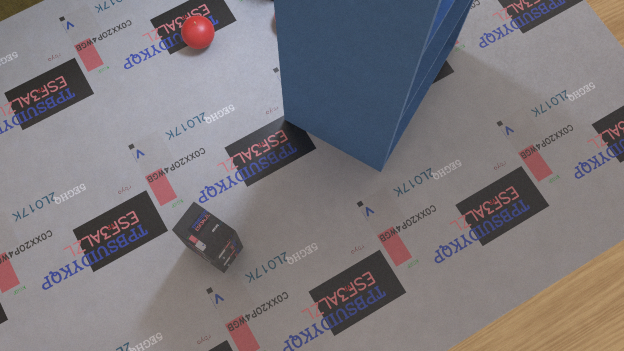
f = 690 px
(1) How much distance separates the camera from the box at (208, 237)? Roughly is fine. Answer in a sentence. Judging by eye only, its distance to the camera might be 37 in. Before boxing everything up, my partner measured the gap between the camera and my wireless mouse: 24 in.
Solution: The depth is 46 in.
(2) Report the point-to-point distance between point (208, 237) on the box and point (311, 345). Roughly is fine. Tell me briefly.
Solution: Estimated: 11 in.
